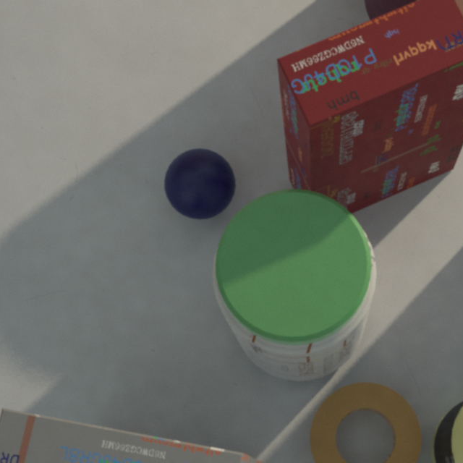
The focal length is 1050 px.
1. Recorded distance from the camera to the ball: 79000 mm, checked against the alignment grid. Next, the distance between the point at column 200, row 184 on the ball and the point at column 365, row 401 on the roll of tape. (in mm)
147 mm
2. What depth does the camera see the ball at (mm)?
Roughly 571 mm. The 79000 mm figure must have the wrong number or unit.
